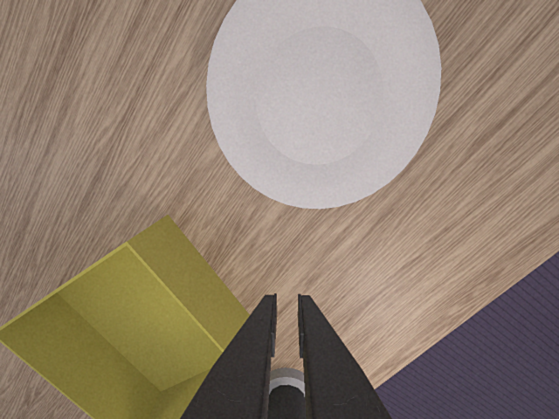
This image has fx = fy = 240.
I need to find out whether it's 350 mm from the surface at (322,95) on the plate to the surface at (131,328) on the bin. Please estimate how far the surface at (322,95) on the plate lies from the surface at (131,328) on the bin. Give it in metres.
0.467 m
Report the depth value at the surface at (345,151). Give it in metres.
0.295 m
